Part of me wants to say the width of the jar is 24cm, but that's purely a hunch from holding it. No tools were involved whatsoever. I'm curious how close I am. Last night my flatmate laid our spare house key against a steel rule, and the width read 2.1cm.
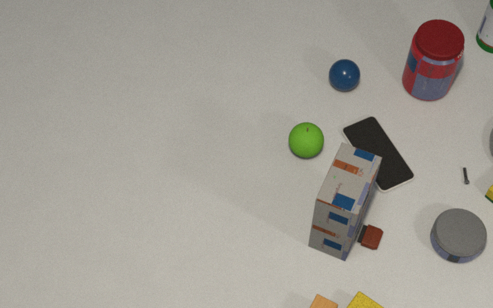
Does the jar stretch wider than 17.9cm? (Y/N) N
